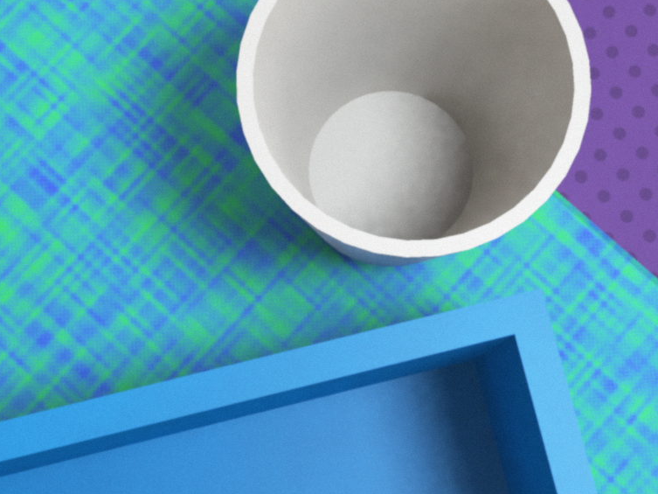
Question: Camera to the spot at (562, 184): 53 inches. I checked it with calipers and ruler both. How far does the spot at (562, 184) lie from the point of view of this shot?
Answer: 53 inches.

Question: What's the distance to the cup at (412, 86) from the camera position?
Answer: 16.3 inches.

